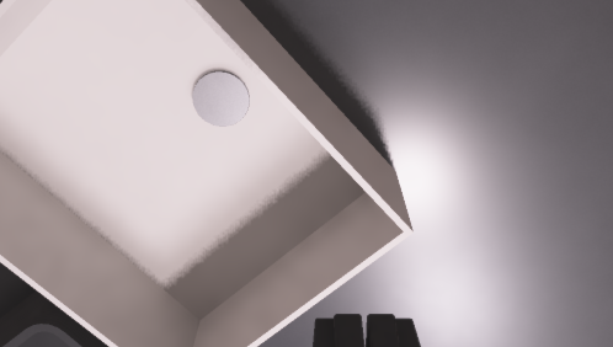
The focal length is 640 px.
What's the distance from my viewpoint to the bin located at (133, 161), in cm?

28.4 cm or so.

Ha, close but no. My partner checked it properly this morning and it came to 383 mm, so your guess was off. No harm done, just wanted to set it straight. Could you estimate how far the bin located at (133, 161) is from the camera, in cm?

38.3 cm.

